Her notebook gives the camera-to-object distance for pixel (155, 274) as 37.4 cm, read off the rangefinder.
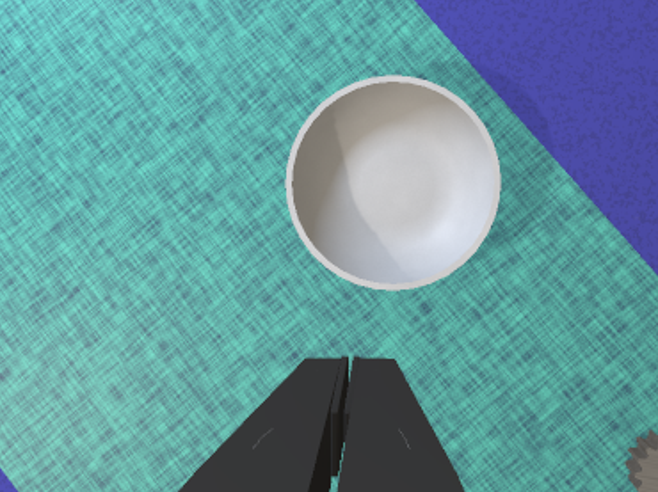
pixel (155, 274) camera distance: 37.4 cm.
